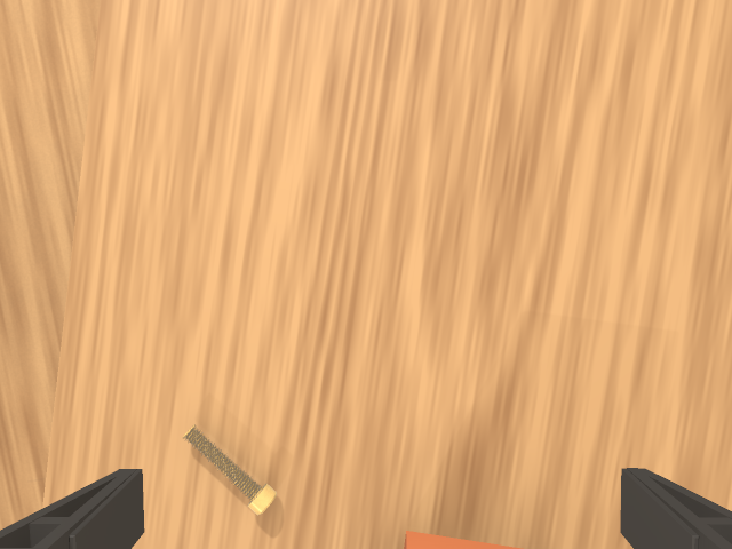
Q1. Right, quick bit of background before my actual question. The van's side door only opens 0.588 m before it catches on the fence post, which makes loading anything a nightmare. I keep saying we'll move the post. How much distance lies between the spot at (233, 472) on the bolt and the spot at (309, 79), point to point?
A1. I get 0.132 m.

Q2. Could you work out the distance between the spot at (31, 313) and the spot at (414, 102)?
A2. approx 0.149 m

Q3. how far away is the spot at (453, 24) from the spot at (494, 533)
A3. About 0.168 m apart.

